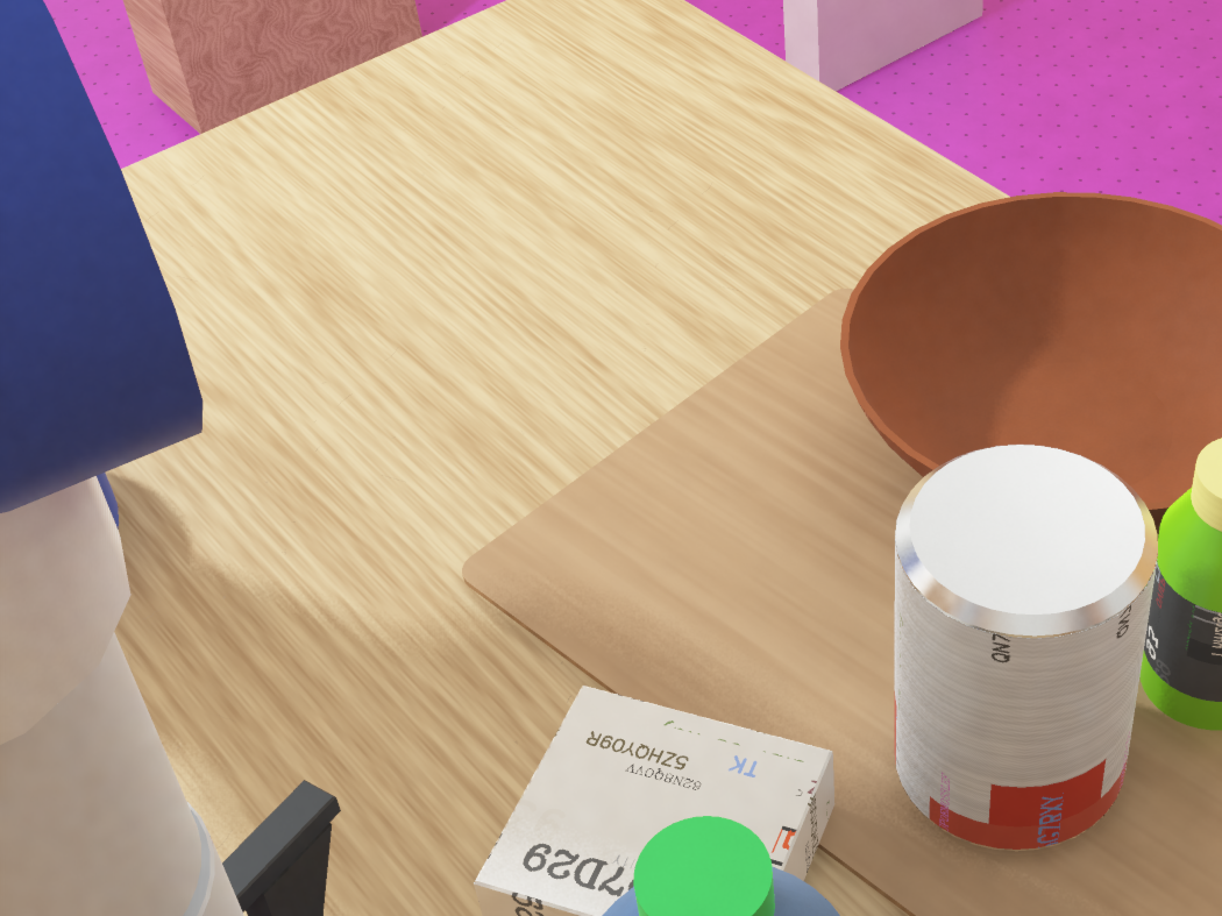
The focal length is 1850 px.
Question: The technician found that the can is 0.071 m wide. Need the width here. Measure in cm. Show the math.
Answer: Real size = 7.1 cm (your figure)
There's nothing to calculate: the width is 7.1 cm.
